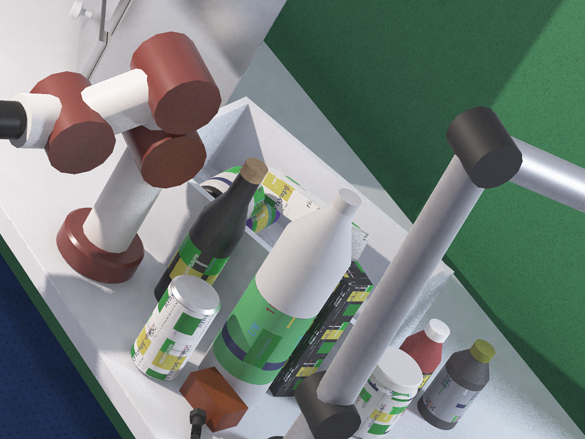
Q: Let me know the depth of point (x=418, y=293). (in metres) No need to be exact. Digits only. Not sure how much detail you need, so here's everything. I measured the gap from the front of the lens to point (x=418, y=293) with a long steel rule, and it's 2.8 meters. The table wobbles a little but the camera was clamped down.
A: 2.8
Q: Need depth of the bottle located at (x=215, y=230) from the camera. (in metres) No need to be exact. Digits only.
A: 3.1
